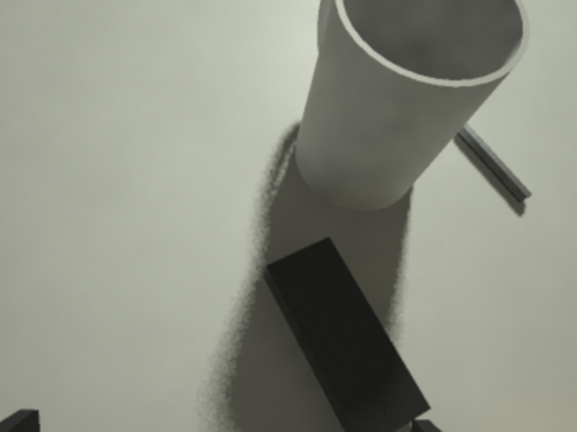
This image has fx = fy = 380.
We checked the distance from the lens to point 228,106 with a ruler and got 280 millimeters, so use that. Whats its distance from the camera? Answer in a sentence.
Point 228,106 is at a depth of 280 millimeters.
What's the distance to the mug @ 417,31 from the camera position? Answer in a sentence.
The camera depth at the mug @ 417,31 is 233 millimeters.
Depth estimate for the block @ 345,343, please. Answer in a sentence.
The camera is separated from the block @ 345,343 by 197 millimeters.
